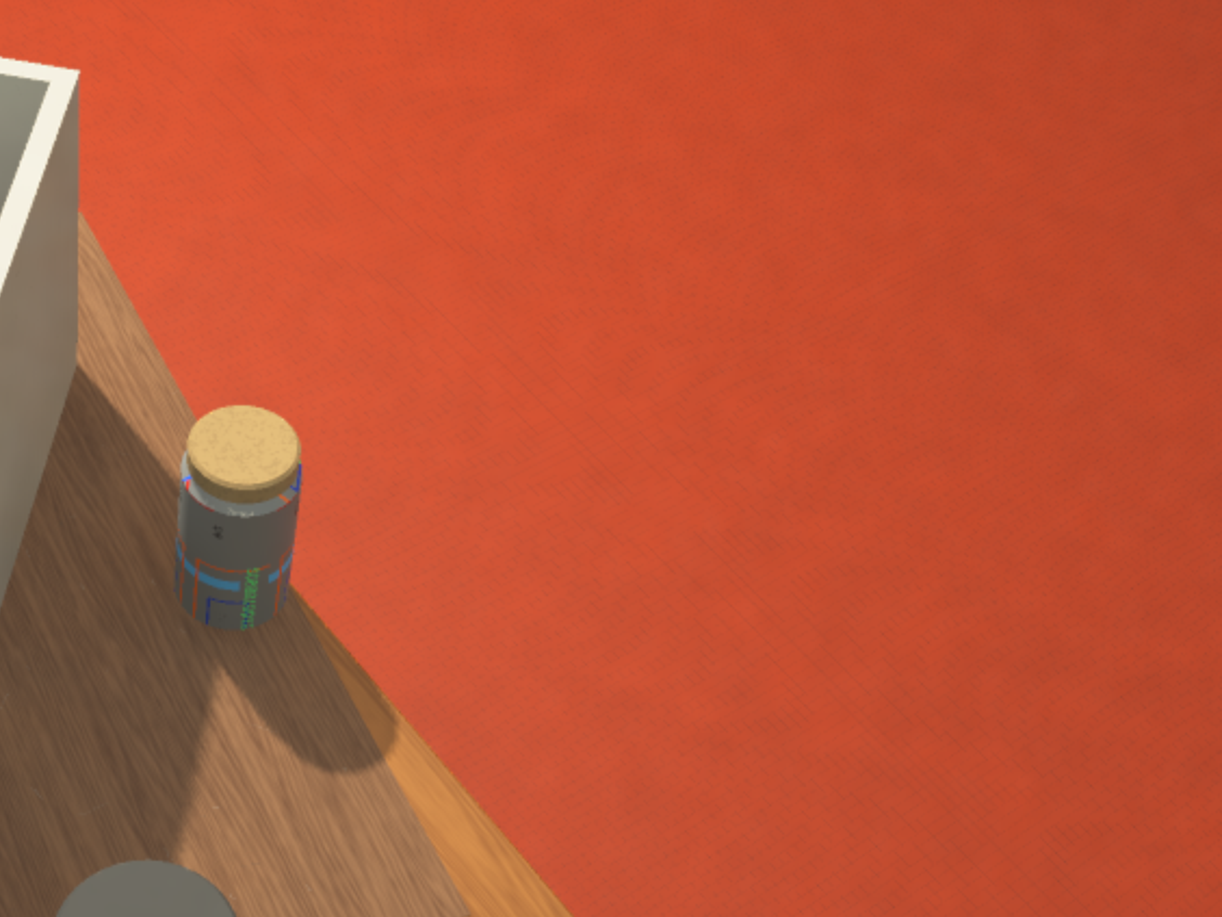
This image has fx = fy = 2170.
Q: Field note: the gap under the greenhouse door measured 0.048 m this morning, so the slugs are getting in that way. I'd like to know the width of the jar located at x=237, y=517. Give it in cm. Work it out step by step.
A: Distance from the camera ≈ 112.2 cm
Endpoints: (178, 510), (296, 525)
Size in the image = √((296 − 178)² + (525 − 510)²) = 119 px
Physical size = distance from the camera × size in the image ÷ focal length = 112.2 × 119 ÷ 2170 = 6.2 cm
